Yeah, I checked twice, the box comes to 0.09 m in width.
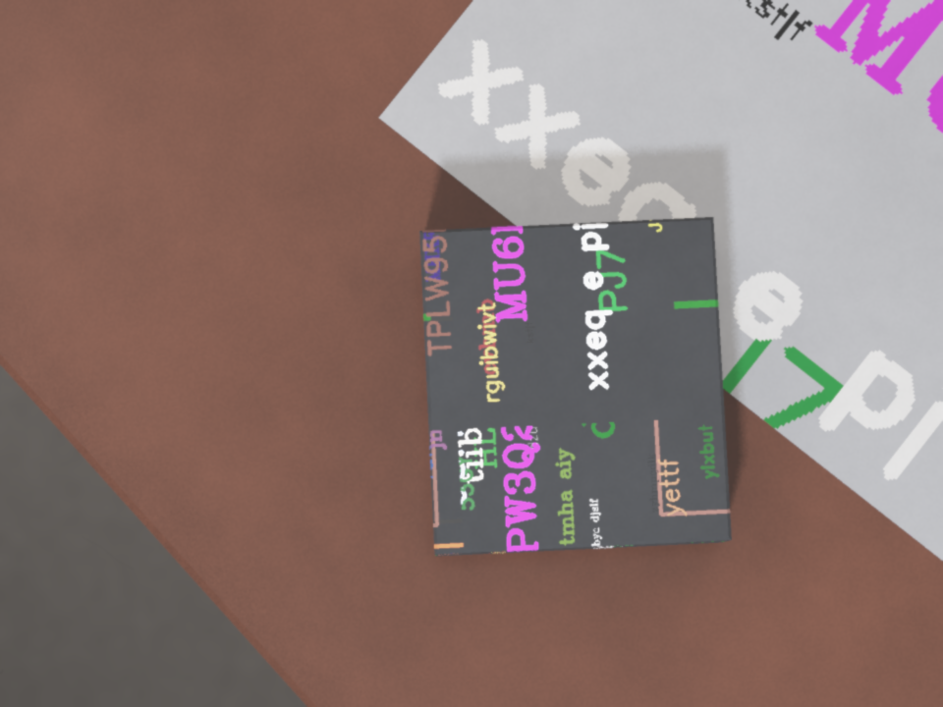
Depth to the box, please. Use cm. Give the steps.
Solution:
Actual size = 9.0 cm (from the question)
Edges: (427, 393), (722, 379)
Size in pixels = sqrt((722 - 427)**2 + (393 - 379)**2) = 295 px
Focal length ~ 2710 px
Distance = focal length * actual size / size in pixels = 2710 * 9.0 / 295 = 82.7 cm
